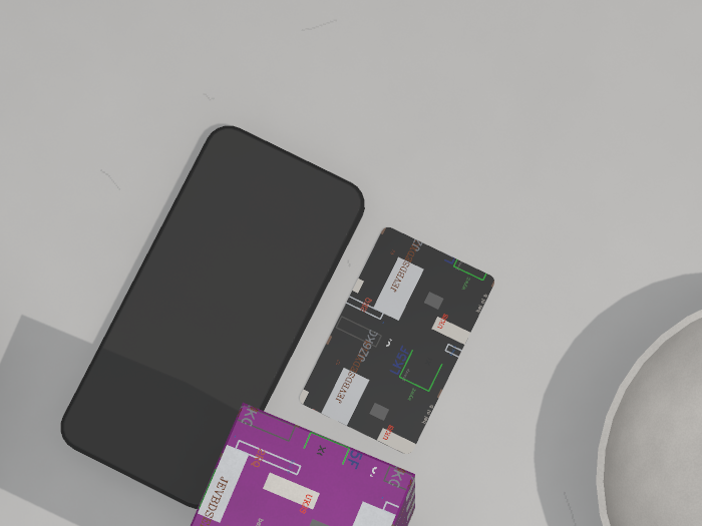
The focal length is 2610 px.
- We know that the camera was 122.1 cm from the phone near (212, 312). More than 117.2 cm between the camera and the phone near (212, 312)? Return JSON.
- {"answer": true}
